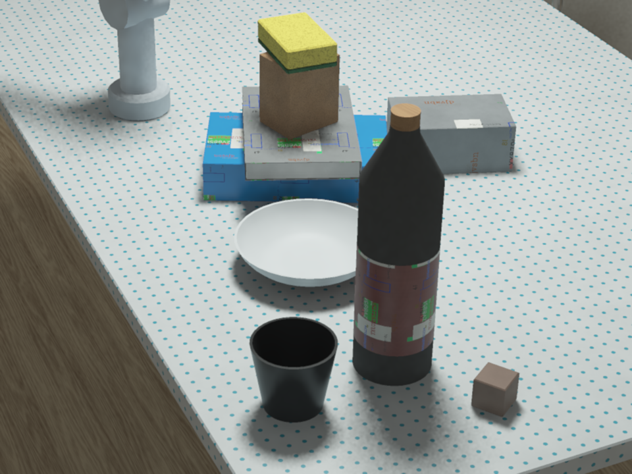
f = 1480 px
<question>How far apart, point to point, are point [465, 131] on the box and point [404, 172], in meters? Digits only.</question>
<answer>0.51</answer>
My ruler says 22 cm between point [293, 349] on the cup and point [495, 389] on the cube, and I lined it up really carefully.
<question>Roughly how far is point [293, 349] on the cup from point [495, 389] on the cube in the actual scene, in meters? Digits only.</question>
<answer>0.22</answer>
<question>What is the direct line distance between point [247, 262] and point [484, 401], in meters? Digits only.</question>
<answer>0.35</answer>
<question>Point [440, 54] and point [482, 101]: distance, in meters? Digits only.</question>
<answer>0.31</answer>
